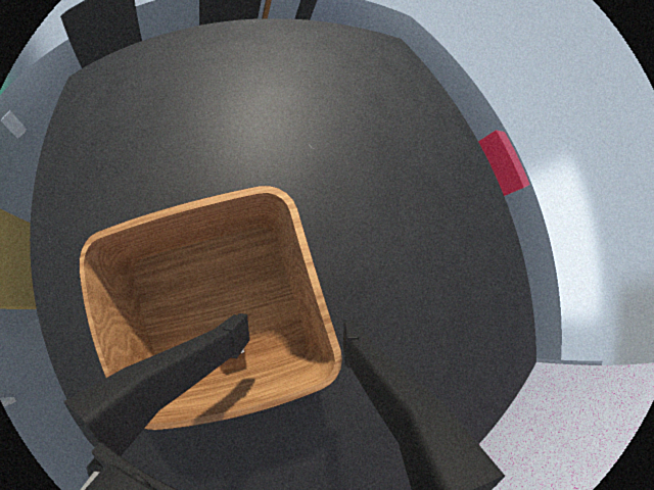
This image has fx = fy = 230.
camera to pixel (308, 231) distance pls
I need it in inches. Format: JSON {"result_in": 9.6}
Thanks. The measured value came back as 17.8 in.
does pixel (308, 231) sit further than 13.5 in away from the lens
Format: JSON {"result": true}
